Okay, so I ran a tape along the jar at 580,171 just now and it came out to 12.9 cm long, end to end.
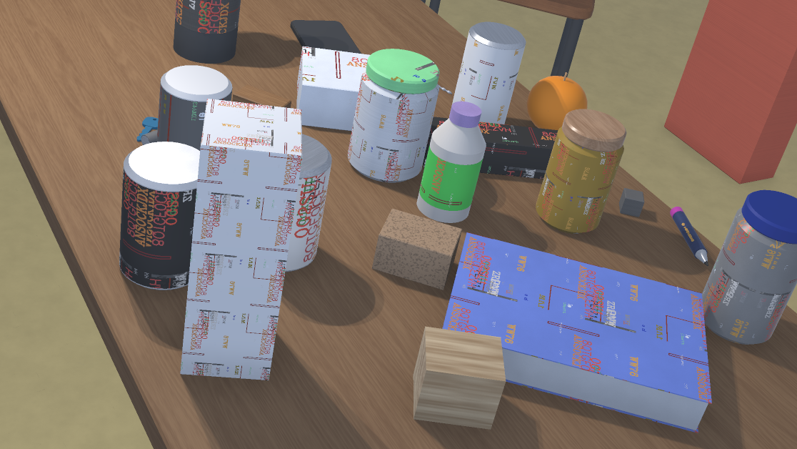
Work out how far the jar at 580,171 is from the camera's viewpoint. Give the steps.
Physical size = 12.9 cm (given)
Edges: (560, 231), (600, 111)
Size in the image = √((600 - 560)² + (231 - 111)²) = 126 px
Focal length ≈ 1060 px
Depth = focal length × physical size / size in the image = 1060 × 12.9 / 126 = 108.5 cm
